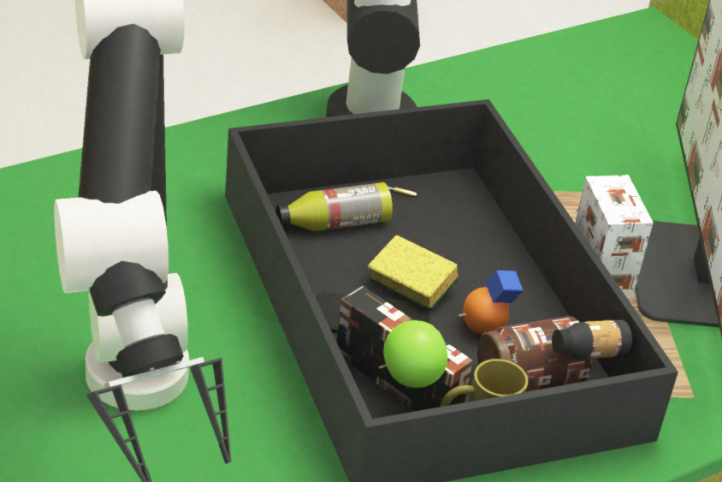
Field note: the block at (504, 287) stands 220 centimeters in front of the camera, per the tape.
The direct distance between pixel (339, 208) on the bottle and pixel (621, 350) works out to 52 centimeters.
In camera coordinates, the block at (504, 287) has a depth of 220 centimeters.
